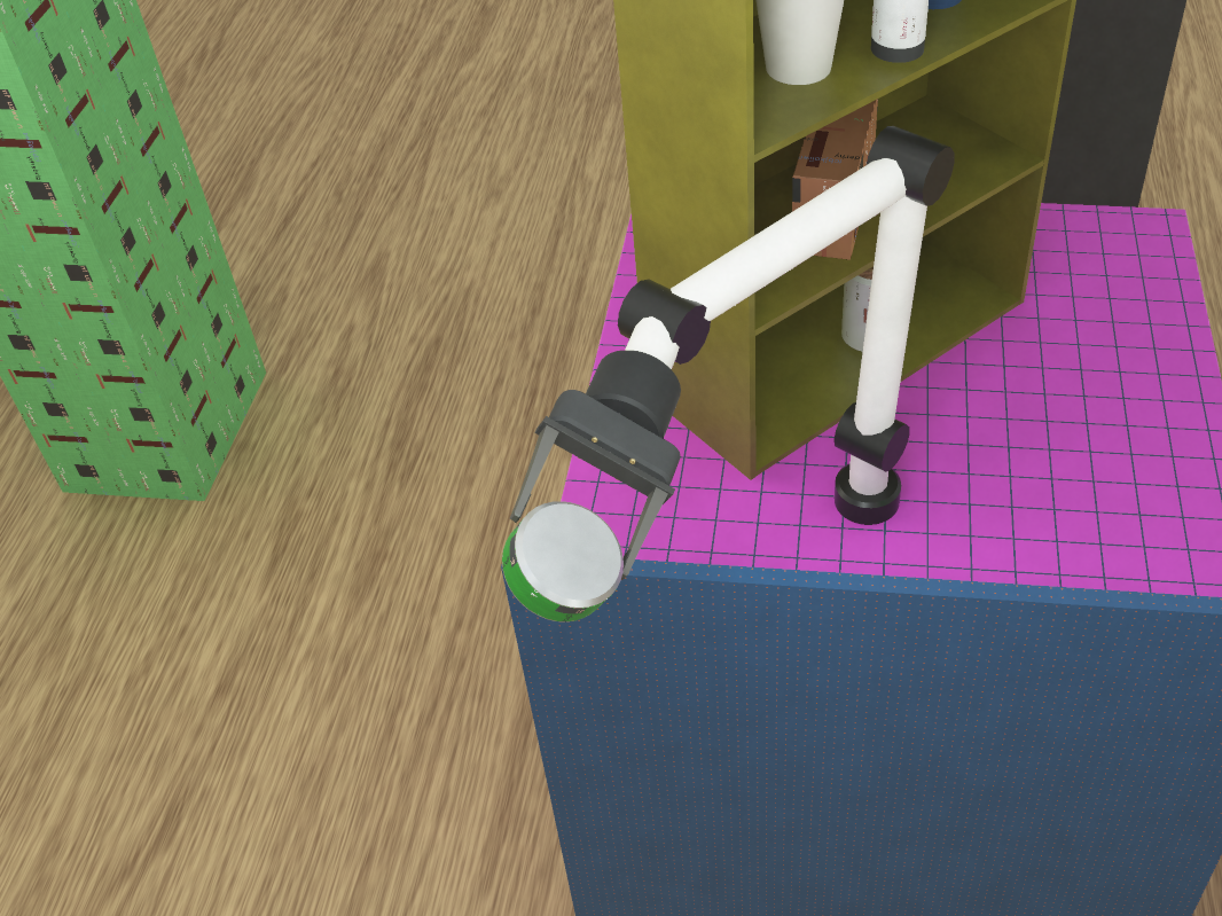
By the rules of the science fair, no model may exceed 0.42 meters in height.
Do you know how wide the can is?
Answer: approx. 0.087 meters
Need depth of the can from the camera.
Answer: approx. 1.006 meters
